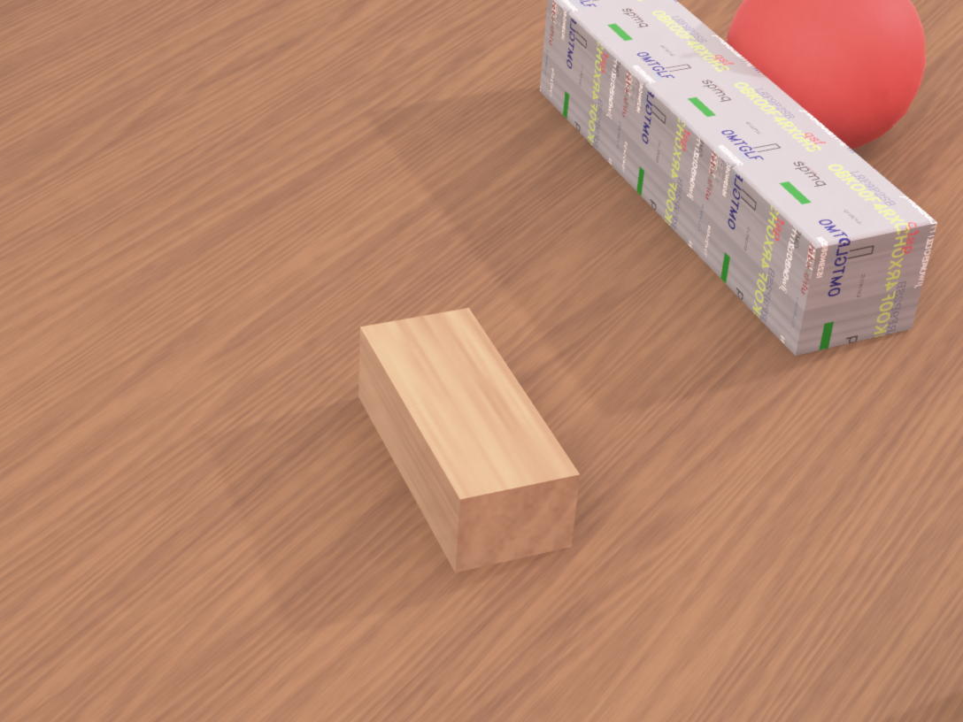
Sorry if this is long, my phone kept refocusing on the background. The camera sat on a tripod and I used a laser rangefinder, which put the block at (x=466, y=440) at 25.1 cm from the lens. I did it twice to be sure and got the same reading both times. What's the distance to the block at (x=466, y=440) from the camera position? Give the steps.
Depth = 25.1 cm (from the question)
No estimate is needed, so the answer is 25.1 cm.
